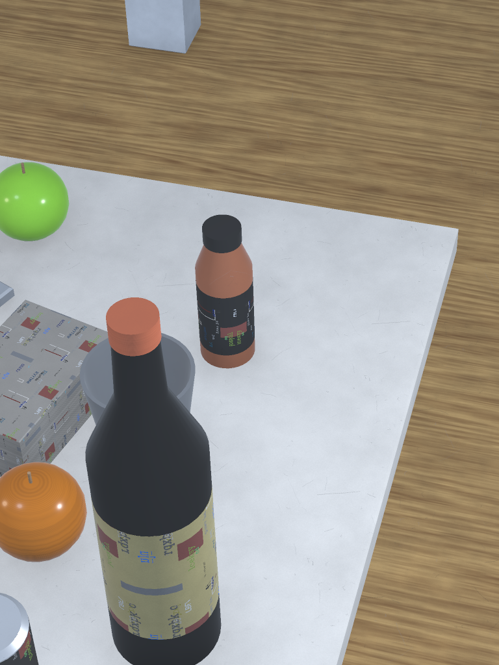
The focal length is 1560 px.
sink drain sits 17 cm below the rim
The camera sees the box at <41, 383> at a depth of 118 cm.
